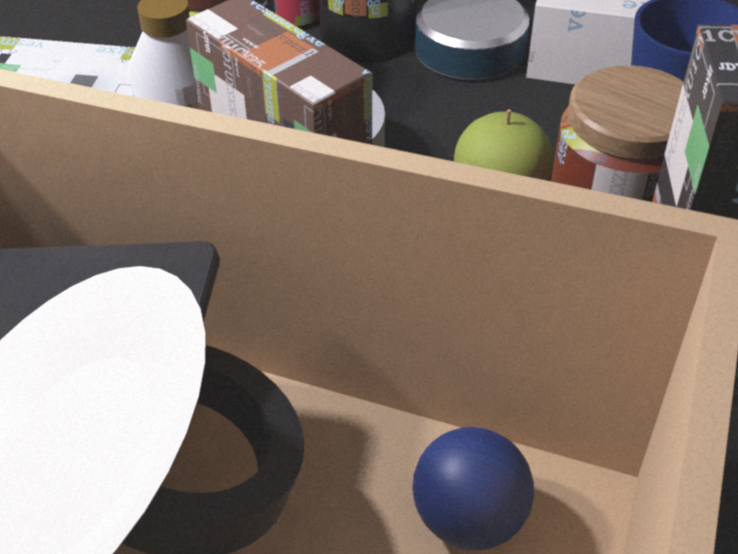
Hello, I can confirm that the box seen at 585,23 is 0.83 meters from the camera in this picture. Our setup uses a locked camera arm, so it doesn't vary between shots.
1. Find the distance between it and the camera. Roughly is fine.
0.83 meters.
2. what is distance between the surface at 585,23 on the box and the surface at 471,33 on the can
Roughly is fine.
0.09 meters.
